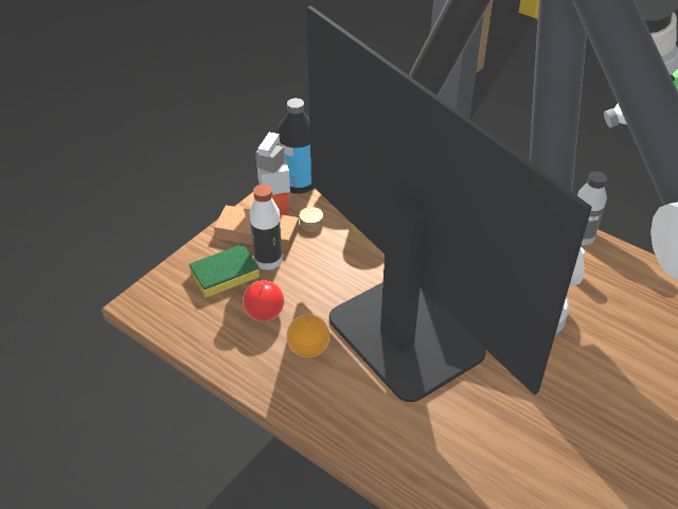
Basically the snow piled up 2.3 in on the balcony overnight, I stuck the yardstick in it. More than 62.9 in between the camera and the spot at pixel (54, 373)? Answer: Yes
